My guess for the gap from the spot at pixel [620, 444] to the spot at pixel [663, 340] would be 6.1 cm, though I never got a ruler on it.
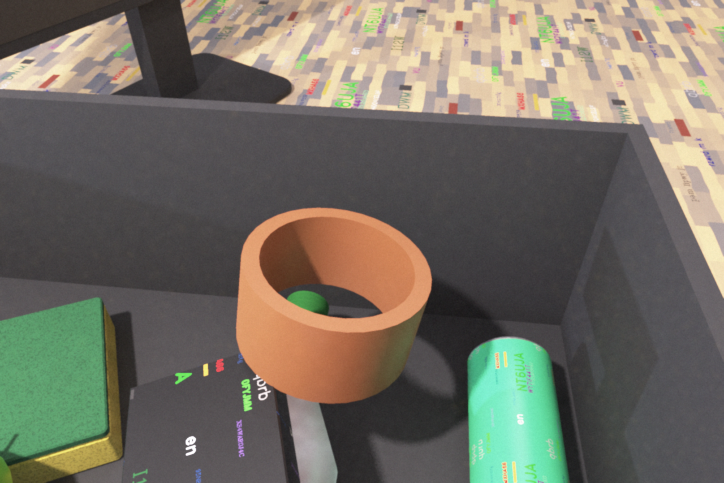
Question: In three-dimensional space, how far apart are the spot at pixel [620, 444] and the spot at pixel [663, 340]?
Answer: Somewhere around 7.3 cm.

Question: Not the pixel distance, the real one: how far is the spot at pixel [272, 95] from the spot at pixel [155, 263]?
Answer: roughly 31.6 cm

